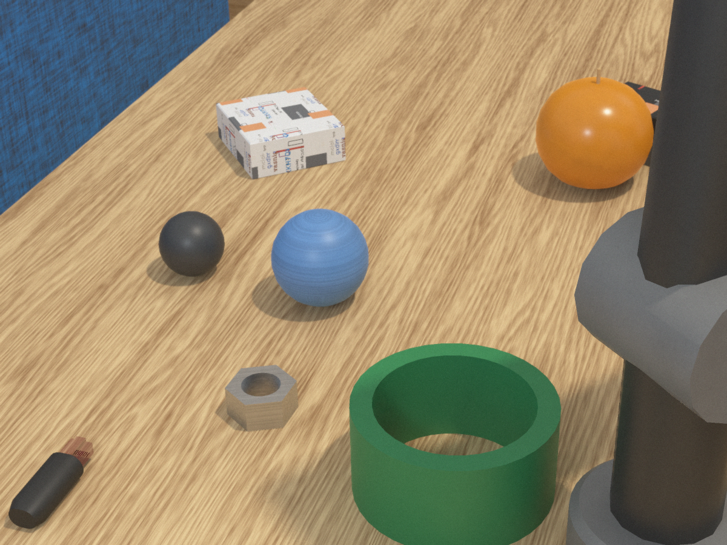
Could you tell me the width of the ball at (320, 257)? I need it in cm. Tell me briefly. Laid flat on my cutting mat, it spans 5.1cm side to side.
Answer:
5.1cm
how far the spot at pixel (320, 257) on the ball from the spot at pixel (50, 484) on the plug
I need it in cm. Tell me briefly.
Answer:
Straight line: 18.4cm.
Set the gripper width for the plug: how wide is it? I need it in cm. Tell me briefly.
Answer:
1.6cm
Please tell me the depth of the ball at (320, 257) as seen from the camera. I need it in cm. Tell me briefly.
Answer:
65.3cm.
